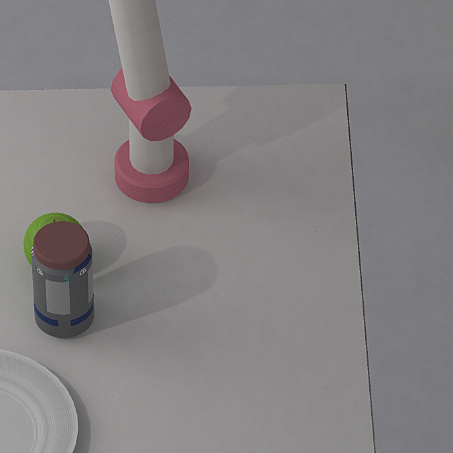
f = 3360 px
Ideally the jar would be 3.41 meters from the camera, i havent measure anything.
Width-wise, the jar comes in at 0.07 meters.
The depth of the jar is 3.9 meters.
